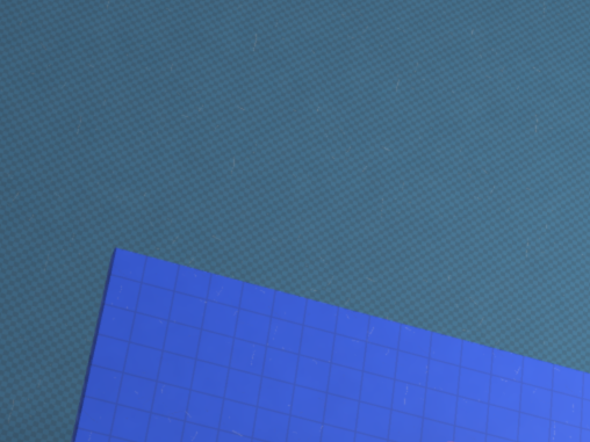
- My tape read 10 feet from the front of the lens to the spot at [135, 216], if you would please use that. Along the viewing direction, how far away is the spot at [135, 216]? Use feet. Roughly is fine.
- The spot at [135, 216] sits 10 feet from the camera.
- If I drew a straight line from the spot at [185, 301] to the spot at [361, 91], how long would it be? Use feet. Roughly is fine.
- A string stretched from the spot at [185, 301] to the spot at [361, 91] would measure 4 feet.
